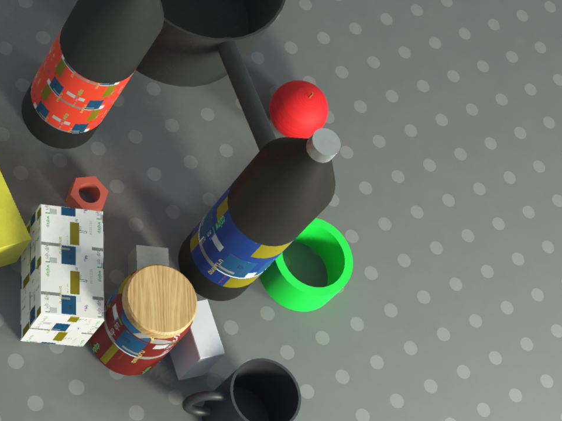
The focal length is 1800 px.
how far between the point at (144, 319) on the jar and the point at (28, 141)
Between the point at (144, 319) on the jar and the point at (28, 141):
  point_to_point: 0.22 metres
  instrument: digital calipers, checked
I get 0.22 metres.
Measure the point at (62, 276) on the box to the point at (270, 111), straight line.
I get 0.28 metres.
